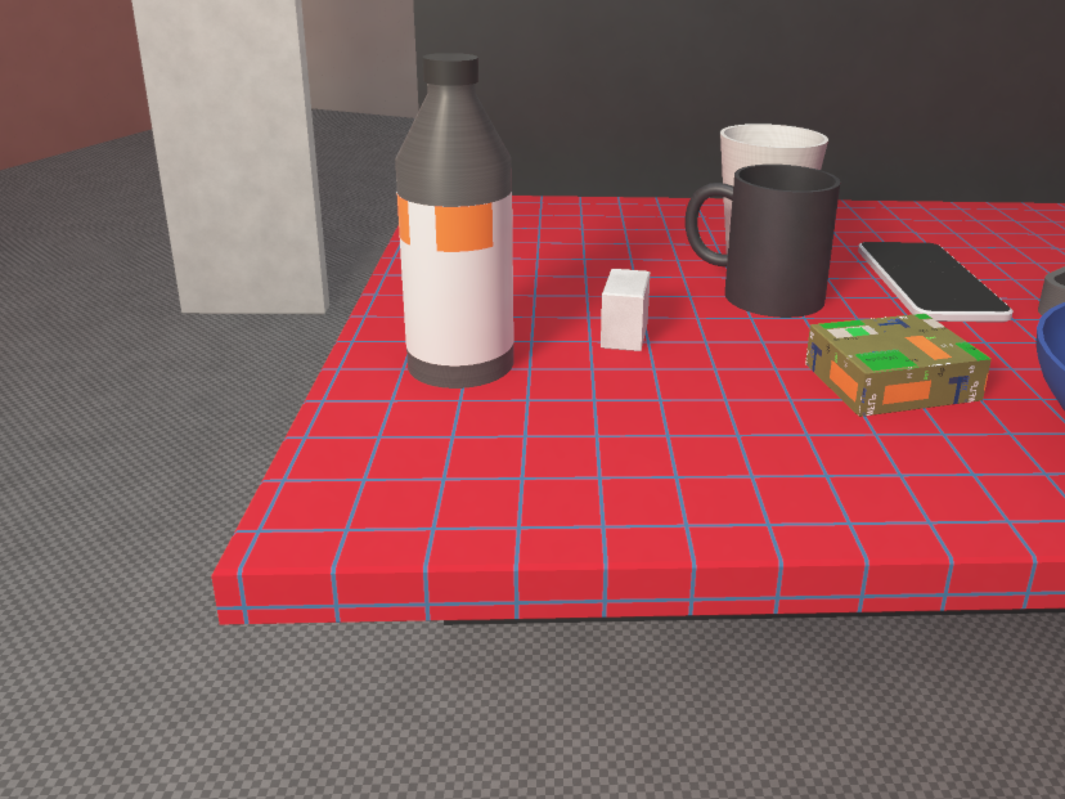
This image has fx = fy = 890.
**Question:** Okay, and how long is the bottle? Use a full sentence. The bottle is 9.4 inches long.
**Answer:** The true length of the bottle, not its pixel size, is 9.4 inches.

